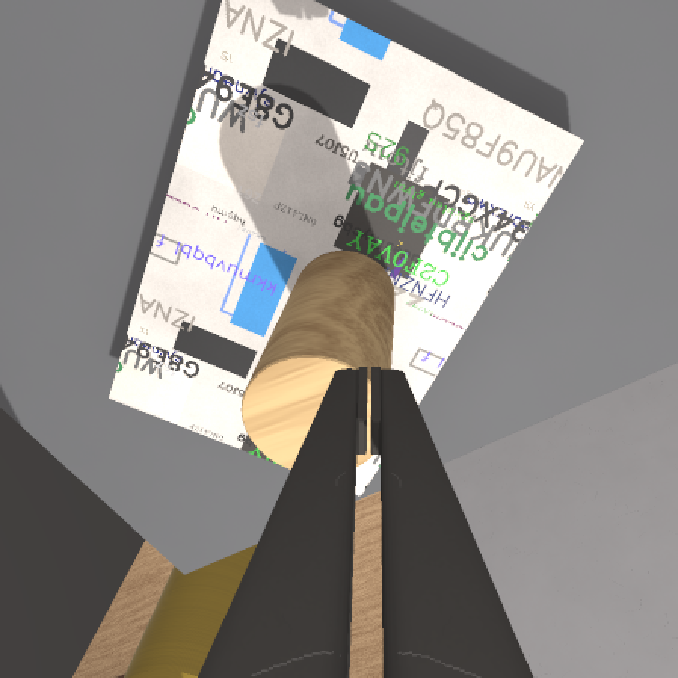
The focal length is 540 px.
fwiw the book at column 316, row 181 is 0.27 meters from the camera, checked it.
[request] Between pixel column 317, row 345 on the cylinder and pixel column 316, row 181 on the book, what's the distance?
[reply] 0.109 meters.
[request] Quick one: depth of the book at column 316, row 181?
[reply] 0.27 meters.
